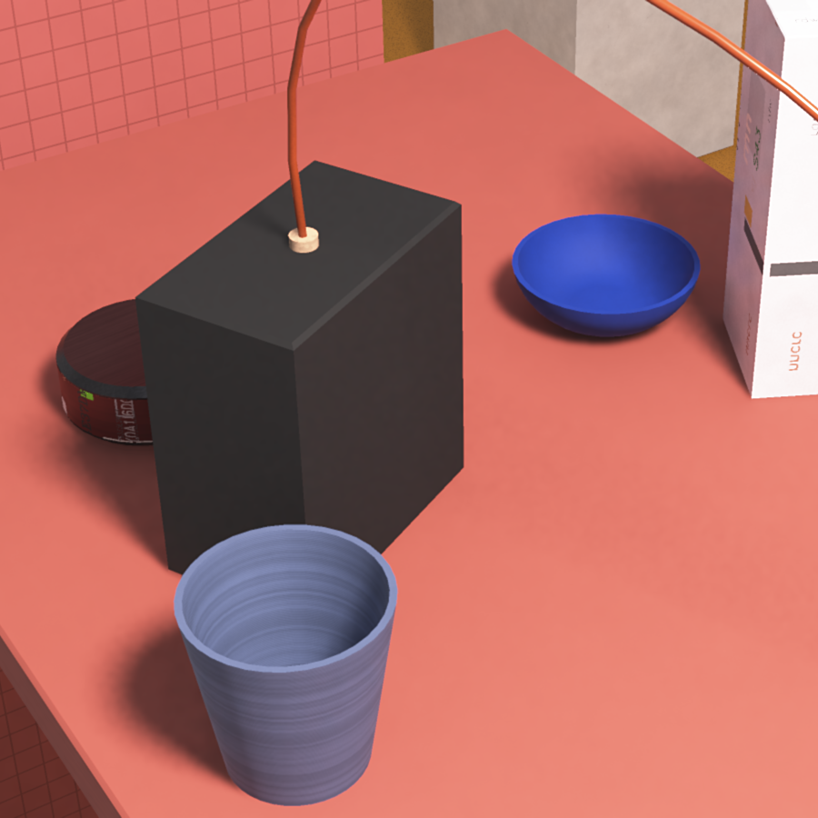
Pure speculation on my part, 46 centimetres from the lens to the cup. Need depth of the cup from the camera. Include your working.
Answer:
Real size ≈ 10.6 cm
Edge pixels: (262, 528), (348, 787)
Size in pixels = sqrt((348 - 262)^2 + (787 - 528)^2) = 273 px
Focal length ≈ 2030 px
Distance = focal length * real size / size in pixels = 2030 * 10.6 / 273 = 78.8 cm
